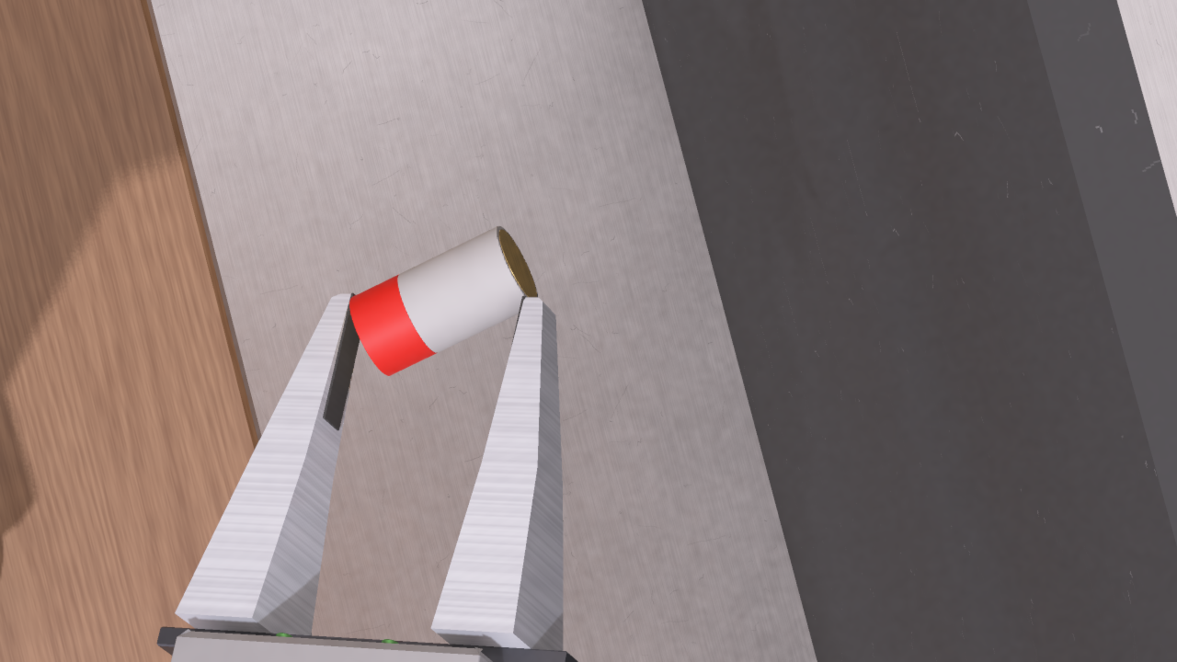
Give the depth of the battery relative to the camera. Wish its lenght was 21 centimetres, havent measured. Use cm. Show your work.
Real span ≈ 5.4 cm
Opposite edges: (362, 341), (525, 261)
Span in pixels = sqrt((525 - 362)^2 + (341 - 261)^2) = 182 px
Focal length ≈ 4070 px
Depth = focal length * real span / span in pixels = 4070 * 5.4 / 182 = 120.8 cm
